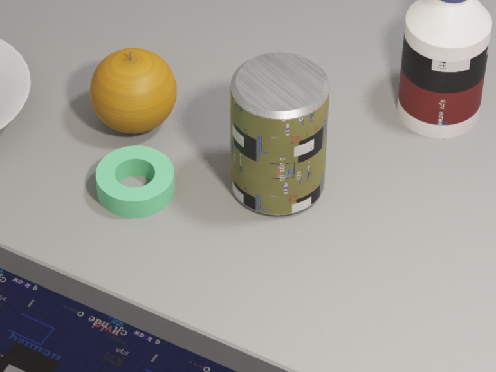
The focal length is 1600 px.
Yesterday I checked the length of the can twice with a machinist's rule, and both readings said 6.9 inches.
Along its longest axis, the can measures 6.9 inches.
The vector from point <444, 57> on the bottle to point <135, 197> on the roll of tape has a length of 14.4 inches.
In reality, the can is 4 inches wide.
